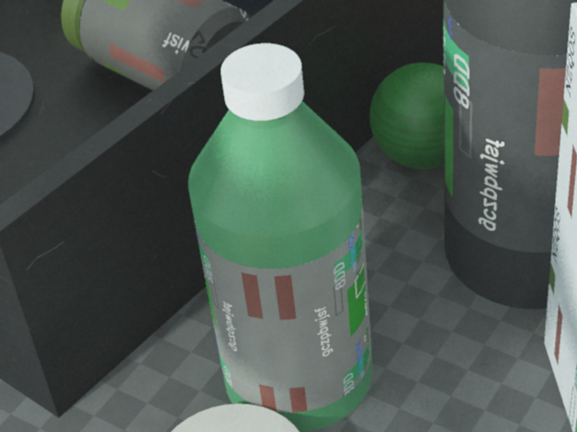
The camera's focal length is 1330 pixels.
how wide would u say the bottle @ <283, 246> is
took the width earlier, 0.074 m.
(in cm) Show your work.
Real size ≈ 7.4 cm (your figure)
So the width is 7.4 cm.
